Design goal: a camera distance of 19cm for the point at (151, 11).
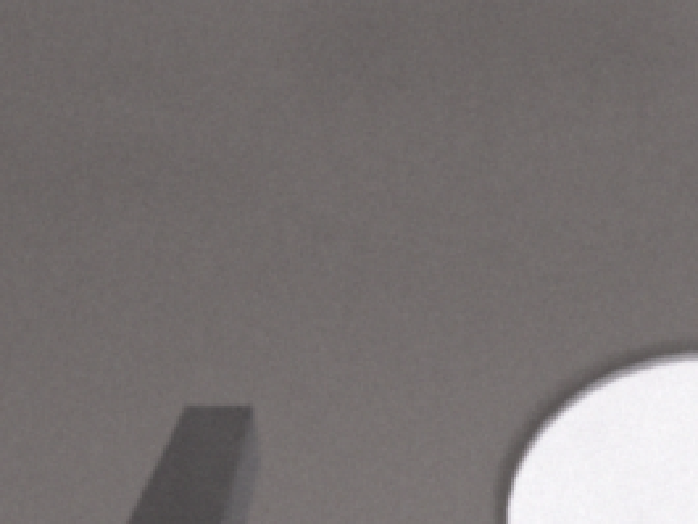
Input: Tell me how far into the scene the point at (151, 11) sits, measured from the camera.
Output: Roughly 23.1cm.
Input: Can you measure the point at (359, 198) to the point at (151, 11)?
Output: Estimated: 6cm.
